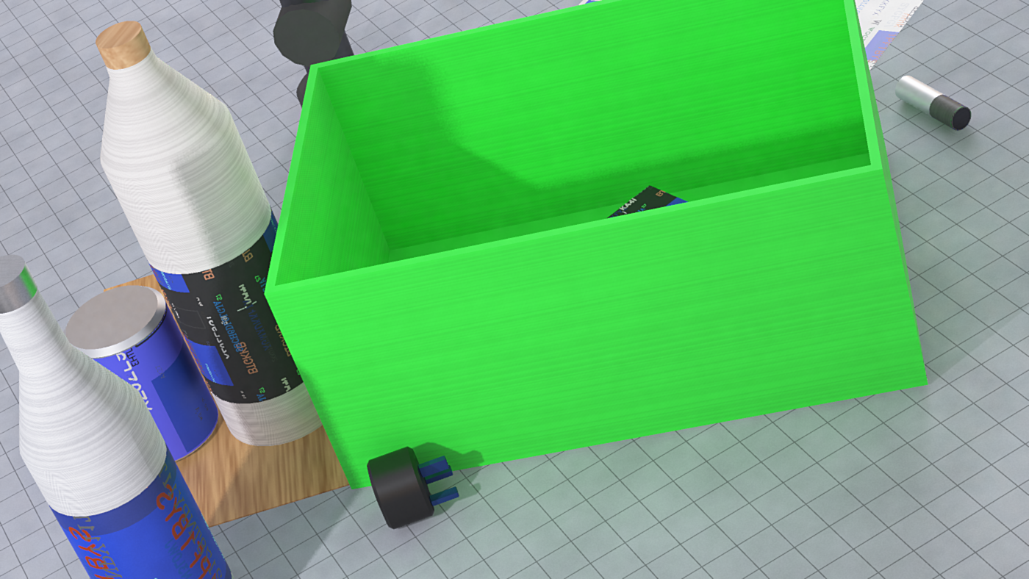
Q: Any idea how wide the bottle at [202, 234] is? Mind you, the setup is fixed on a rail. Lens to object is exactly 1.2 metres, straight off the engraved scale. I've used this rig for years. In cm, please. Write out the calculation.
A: Depth = 120.0 cm (from the question)
Endpoints: (147, 260), (267, 202)
Span in pixels = √((267 − 147)² + (260 − 202)²) = 133 px
Focal length ≈ 2140 px
Actual span = depth × span in pixels / focal length = 120.0 × 133 / 2140 = 7.5 cm
